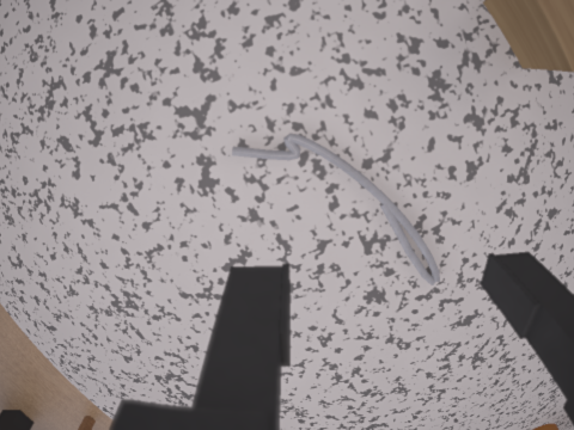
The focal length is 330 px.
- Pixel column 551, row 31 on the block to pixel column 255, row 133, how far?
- Approximately 12.1 centimeters
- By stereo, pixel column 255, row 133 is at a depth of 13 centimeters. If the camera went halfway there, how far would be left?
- 6.5 centimeters
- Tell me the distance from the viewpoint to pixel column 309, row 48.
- Approximately 11.5 centimeters
